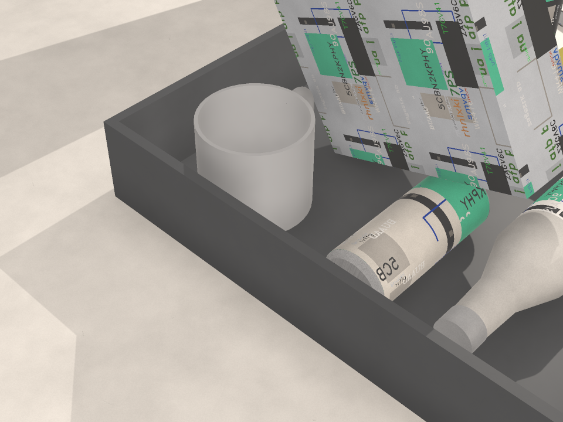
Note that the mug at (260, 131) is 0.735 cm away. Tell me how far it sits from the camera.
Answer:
0.735 cm can't be right. It looks like about 0.735 meters.
